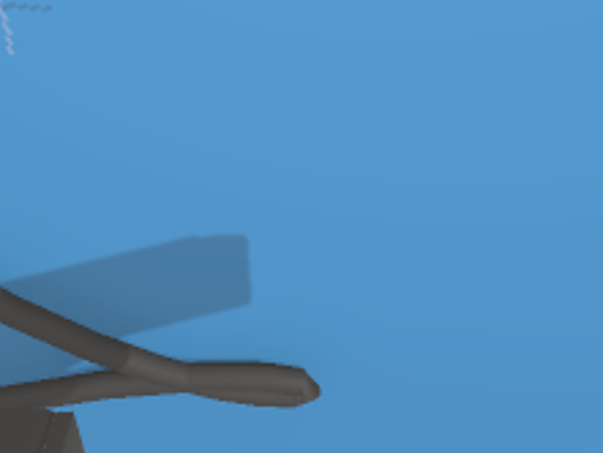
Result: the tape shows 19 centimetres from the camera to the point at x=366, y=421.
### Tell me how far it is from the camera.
19 centimetres.

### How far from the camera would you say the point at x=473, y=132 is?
14.3 centimetres.

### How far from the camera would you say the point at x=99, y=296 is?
16.9 centimetres.

